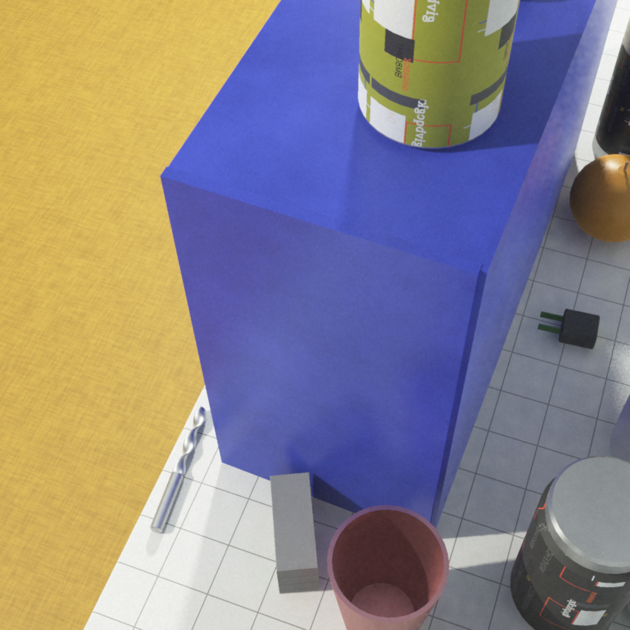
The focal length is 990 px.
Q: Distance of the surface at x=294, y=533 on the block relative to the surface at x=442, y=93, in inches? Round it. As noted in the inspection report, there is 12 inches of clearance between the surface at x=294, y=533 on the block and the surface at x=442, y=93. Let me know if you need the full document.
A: 12 inches
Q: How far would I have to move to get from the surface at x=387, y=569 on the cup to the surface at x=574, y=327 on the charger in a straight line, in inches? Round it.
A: 9 inches
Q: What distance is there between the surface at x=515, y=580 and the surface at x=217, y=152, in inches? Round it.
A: 13 inches
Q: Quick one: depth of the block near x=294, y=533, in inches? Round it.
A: 24 inches
